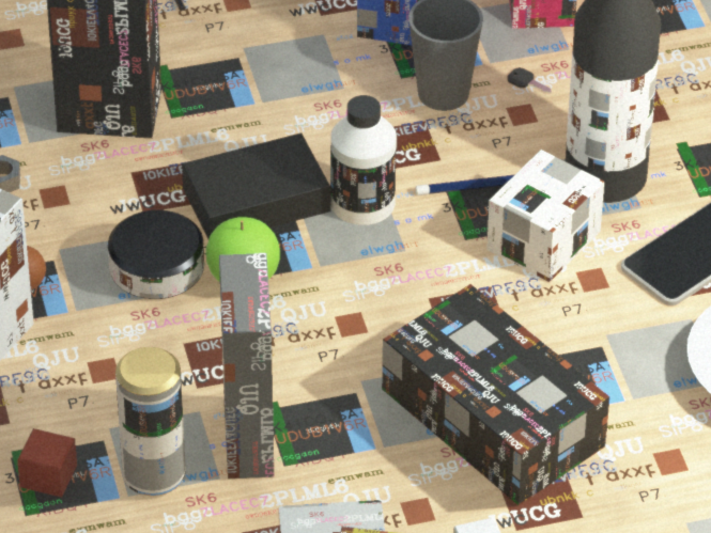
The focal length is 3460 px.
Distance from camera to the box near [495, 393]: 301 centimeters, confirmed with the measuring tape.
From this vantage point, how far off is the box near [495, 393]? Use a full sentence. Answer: The distance between the lens and the box near [495, 393] is 301 centimeters.
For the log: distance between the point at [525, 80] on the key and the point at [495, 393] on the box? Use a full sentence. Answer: From the point at [525, 80] on the key to the point at [495, 393] on the box it is 48 centimeters.
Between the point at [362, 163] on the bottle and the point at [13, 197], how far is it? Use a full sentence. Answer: The straight-line distance between the point at [362, 163] on the bottle and the point at [13, 197] is 34 centimeters.
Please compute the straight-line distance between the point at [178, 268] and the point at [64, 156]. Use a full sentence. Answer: The straight-line distance between the point at [178, 268] and the point at [64, 156] is 22 centimeters.
